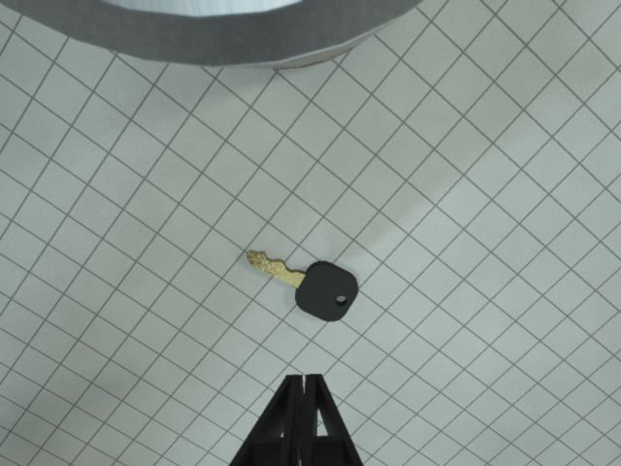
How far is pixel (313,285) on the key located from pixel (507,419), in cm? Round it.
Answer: ~10 cm.
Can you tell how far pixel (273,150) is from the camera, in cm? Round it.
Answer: ~15 cm.
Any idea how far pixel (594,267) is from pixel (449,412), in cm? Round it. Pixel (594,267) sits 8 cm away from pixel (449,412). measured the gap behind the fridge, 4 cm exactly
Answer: 8 cm.
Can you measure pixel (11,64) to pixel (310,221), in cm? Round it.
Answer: ~11 cm.
